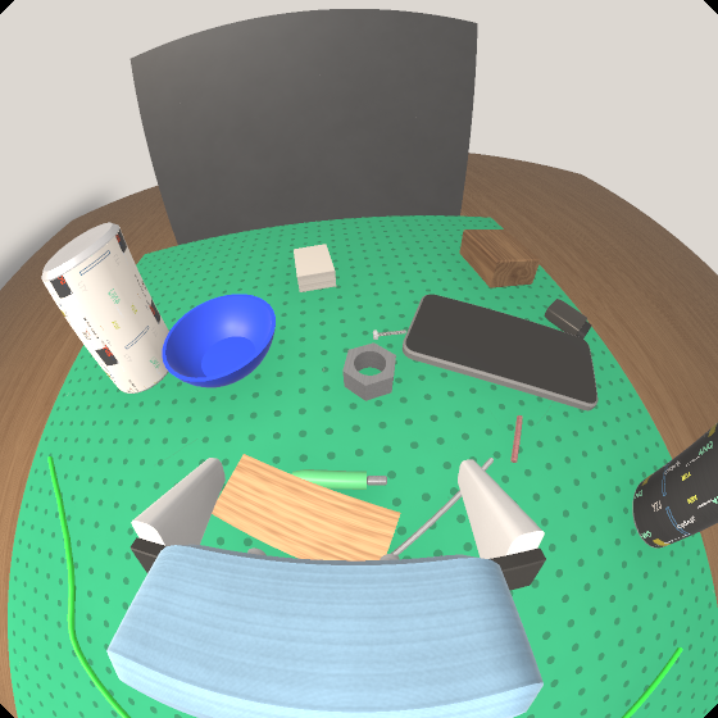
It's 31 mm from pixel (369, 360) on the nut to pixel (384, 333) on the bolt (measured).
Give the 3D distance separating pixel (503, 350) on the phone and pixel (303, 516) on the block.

177 mm

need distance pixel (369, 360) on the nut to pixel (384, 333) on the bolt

31 mm

